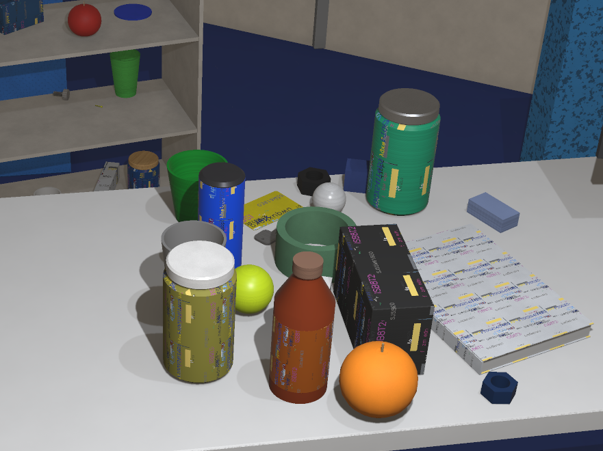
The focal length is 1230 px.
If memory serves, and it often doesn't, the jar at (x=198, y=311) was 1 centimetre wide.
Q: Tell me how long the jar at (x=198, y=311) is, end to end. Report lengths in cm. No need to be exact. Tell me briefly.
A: Along its longest axis, the jar at (x=198, y=311) measures 15 centimetres.
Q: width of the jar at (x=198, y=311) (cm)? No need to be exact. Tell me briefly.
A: The jar at (x=198, y=311) measures 7 centimetres across.
